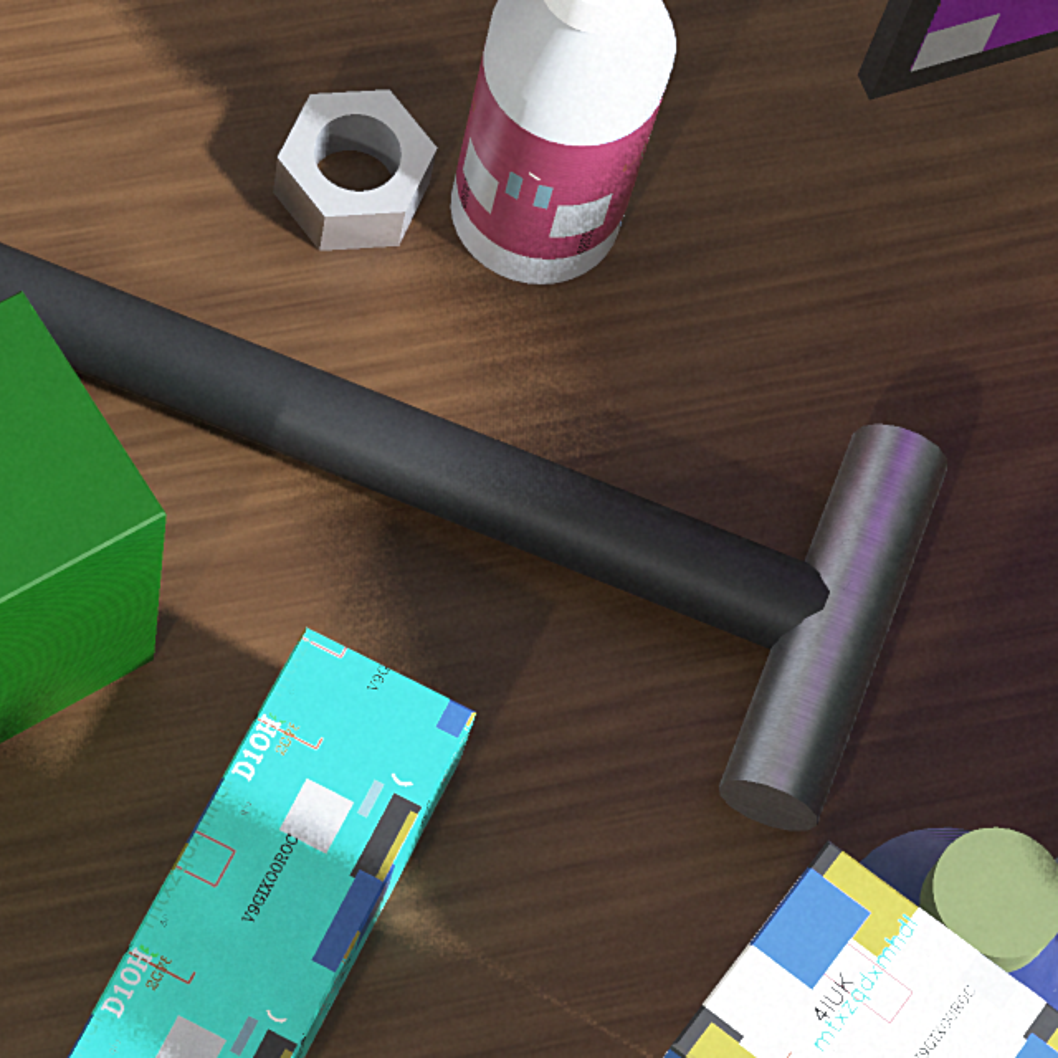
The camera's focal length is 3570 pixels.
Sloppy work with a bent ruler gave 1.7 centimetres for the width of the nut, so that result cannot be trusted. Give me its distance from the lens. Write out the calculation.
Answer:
Actual span ~ 4.0 cm
Edges: (289, 137), (419, 202)
Apparent span = sqrt((419 - 289)**2 + (202 - 137)**2) = 145 px
Distance = focal length * actual span / apparent span = 3570 * 4.0 / 145 = 98.5 cm
